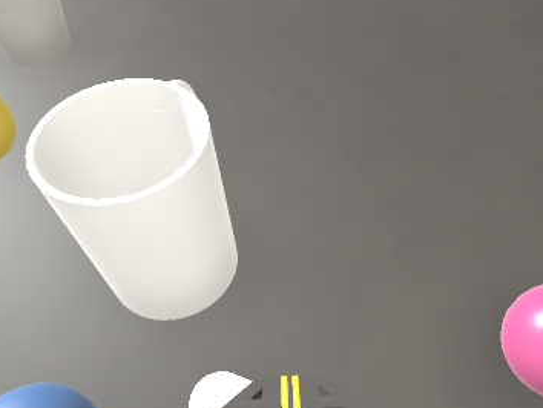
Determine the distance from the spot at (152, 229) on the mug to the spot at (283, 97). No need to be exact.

My estimate is 22 centimeters.

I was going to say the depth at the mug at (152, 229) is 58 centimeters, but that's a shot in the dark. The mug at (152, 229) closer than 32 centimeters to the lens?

Yes

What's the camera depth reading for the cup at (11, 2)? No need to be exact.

Its depth is about 37 centimeters.

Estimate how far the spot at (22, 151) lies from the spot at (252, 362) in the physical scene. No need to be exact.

It's about 24 centimeters.

